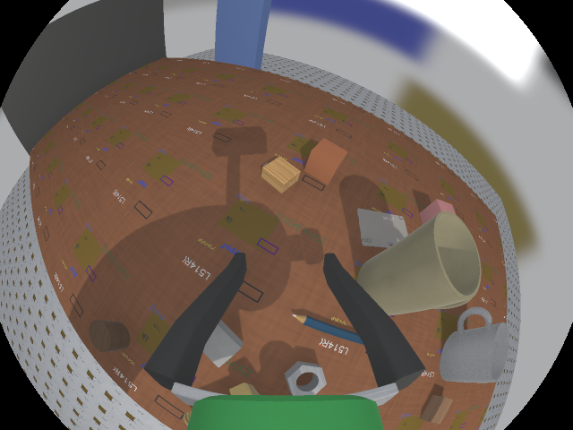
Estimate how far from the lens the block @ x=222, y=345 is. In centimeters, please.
It's 11.3 cm away.

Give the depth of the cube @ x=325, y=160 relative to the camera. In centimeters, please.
I'd estimate 22.7 cm.

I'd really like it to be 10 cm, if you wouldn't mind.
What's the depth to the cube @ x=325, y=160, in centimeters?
Maybe 22.7 cm.

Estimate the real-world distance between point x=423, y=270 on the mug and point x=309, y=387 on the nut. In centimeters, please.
I'd say 14.1 cm.

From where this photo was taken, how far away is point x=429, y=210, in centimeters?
24.4 cm.

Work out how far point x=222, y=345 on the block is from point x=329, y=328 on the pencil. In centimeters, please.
My estimate is 9.8 cm.

